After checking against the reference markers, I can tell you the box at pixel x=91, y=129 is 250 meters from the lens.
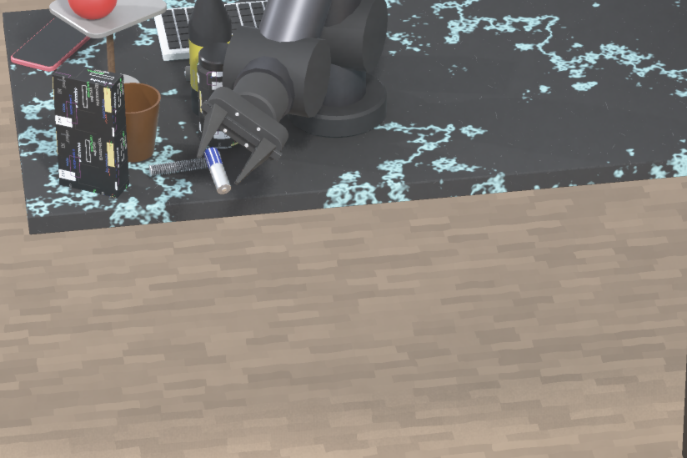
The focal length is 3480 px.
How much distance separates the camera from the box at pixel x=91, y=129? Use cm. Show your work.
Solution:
250 meters can't be right, so I'll go by the picture.
Actual size: about 9.7 cm
Endpoints: (56, 132), (125, 128)
Size in pixels = sqrt((125 - 56)^2 + (132 - 128)^2) = 69 px
Distance from the camera = focal length * actual size / size in pixels = 3480 * 9.7 / 69 = 489.2 cm
